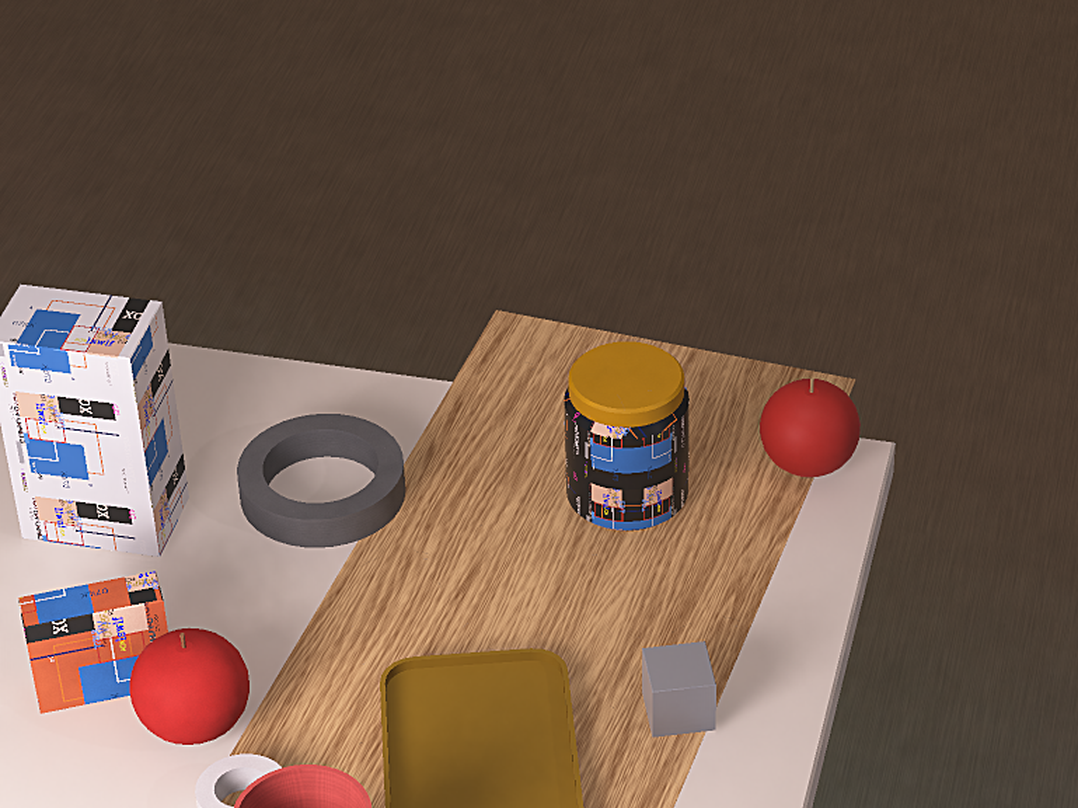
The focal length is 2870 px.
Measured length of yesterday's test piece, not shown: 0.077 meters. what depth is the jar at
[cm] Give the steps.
Physical span ~ 12.2 cm
Endpoints: (626, 341), (626, 529)
Apparent span = 529 - 341 = 188 px
Depth = focal length * physical span / apparent span = 2870 * 12.2 / 188 = 186.2 cm
